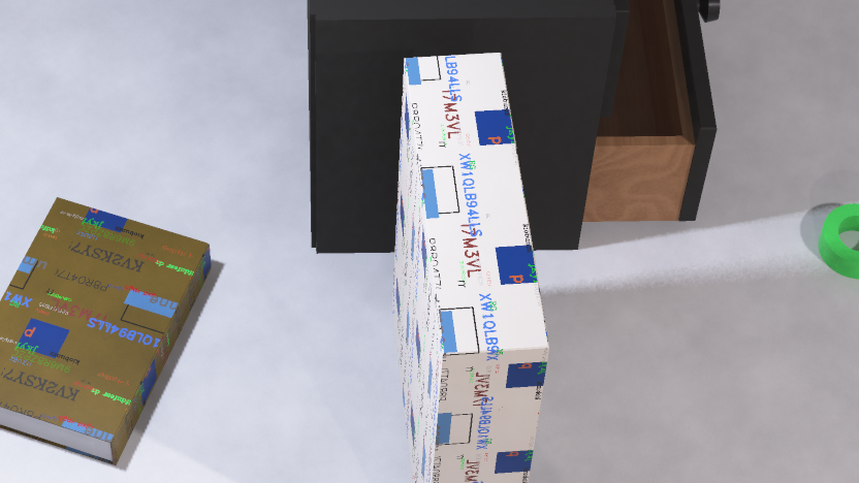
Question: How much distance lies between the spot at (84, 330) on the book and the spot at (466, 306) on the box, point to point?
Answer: 1.2 feet

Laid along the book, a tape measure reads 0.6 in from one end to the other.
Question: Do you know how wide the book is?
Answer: 0.4 feet

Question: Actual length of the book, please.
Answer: I think there's been a mix-up: it looks like 0.6 feet, not 0.6 in.

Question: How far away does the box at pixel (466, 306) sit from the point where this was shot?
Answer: 4 feet

